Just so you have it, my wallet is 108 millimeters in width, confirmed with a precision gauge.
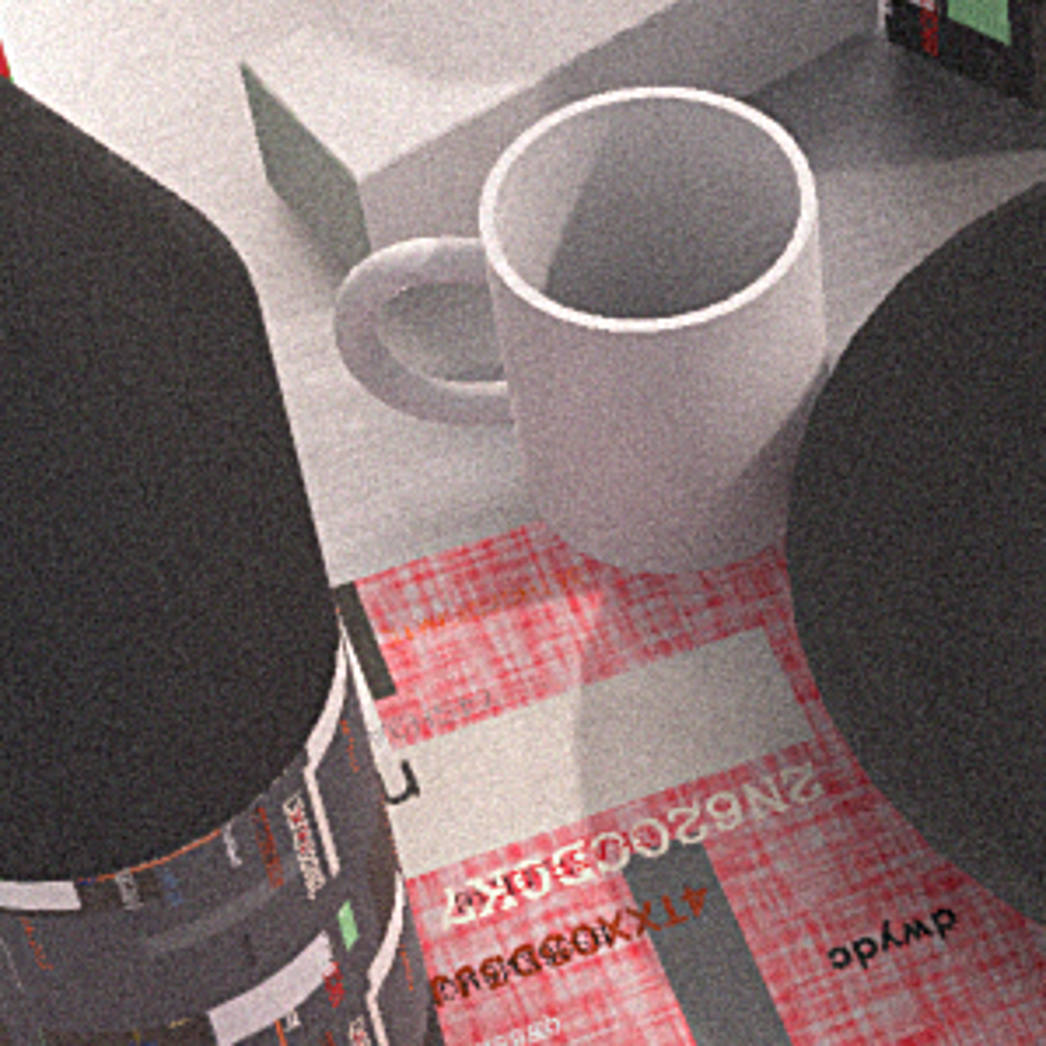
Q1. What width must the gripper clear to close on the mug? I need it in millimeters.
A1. 88 millimeters or so.

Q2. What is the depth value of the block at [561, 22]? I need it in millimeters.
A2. 888 millimeters or so.

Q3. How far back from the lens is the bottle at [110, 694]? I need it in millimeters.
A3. Depth: 567 millimeters.

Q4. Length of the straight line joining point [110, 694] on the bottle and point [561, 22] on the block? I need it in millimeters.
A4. Looks like 353 millimeters.

